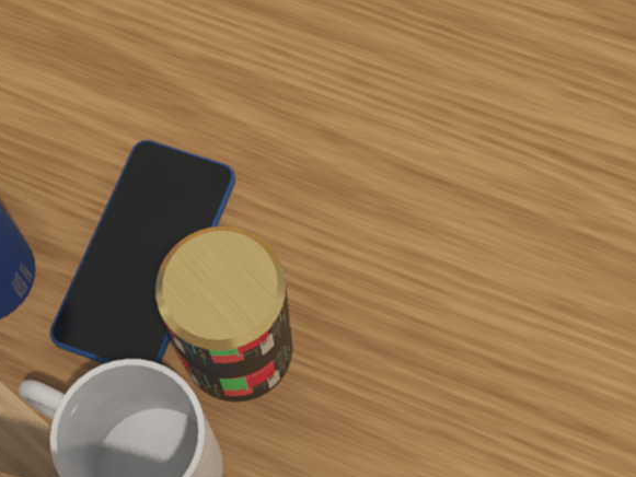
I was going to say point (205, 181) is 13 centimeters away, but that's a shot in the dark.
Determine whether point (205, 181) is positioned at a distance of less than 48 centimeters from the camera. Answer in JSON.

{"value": false}

